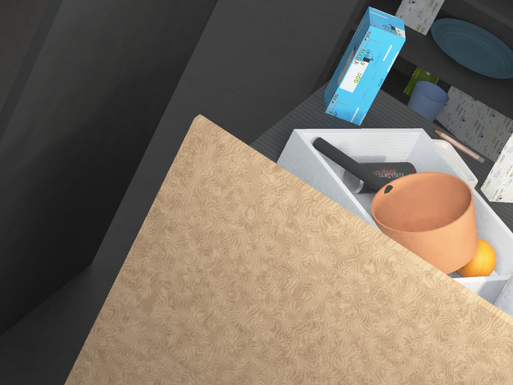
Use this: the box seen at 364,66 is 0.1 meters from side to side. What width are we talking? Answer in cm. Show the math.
True span = 10.0 cm (given)
So the width is 10.0 cm.
